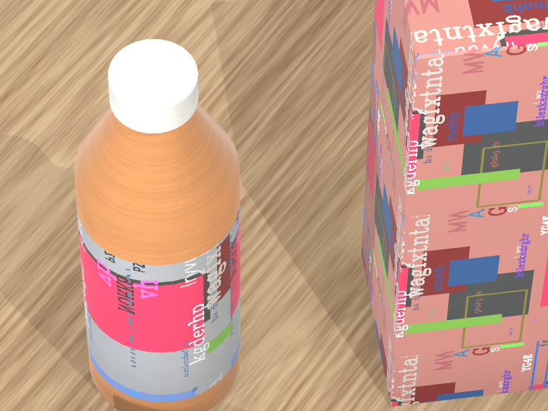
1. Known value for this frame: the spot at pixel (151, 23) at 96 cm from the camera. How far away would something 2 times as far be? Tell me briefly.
That would be 192 cm.
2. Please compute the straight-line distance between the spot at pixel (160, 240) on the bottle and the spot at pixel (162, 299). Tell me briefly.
2.8 cm
